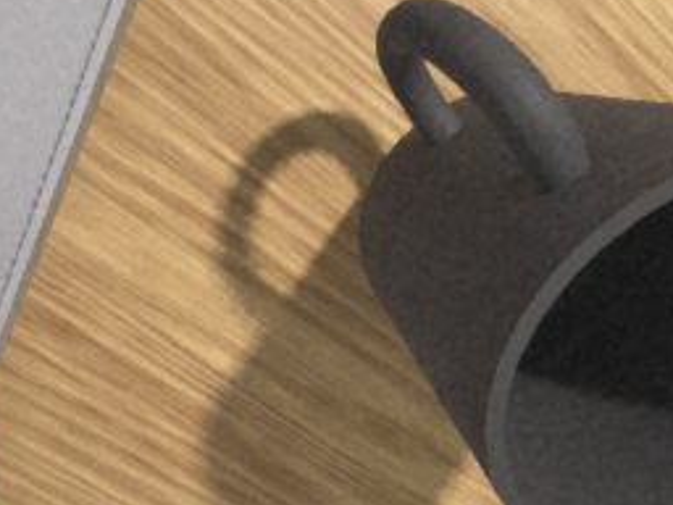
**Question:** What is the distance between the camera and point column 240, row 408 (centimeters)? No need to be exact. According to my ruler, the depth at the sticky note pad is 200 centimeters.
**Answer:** 22 centimeters

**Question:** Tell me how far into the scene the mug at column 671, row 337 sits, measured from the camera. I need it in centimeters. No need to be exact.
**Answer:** 18 centimeters

